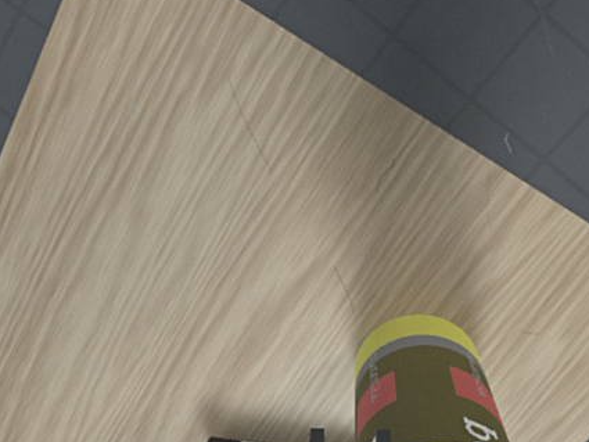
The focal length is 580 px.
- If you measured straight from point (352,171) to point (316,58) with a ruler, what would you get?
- 4 centimeters
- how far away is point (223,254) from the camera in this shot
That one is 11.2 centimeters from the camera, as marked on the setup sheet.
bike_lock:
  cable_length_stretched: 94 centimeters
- 11.2 centimeters
